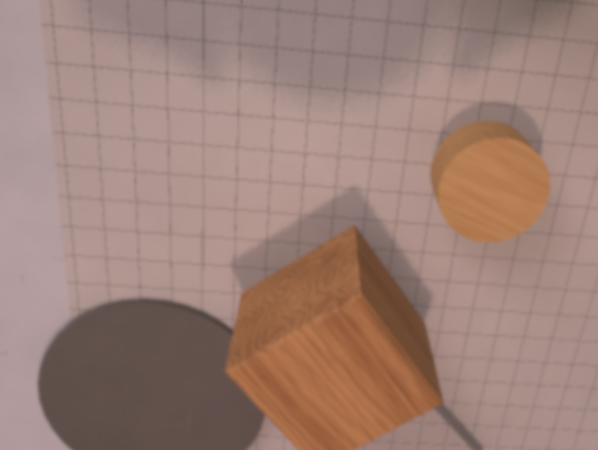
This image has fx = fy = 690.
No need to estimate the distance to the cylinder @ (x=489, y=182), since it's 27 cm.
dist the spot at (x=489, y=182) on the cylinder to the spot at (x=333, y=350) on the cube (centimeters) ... 9.1
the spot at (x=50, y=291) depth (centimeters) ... 32.6
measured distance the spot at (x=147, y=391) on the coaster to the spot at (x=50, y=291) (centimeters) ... 6.6
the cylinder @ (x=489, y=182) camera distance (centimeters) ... 27
